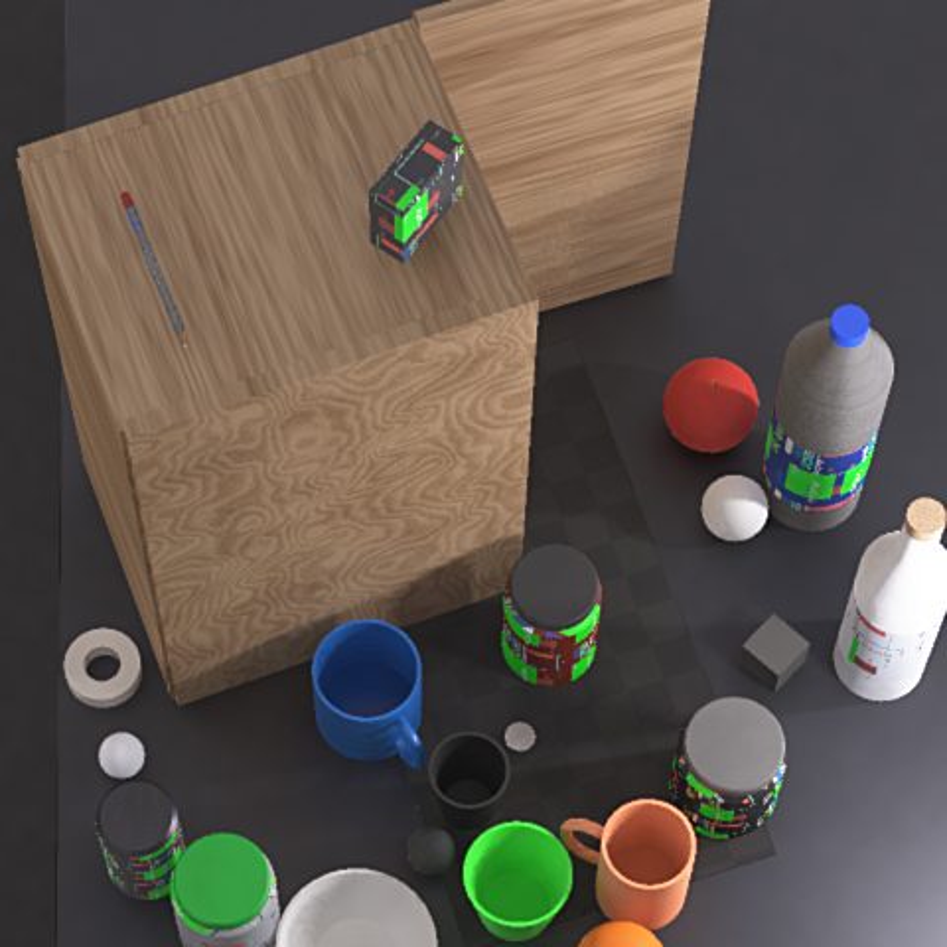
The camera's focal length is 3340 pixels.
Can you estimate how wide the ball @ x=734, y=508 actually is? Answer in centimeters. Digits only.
5
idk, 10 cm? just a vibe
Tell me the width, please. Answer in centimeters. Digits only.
5
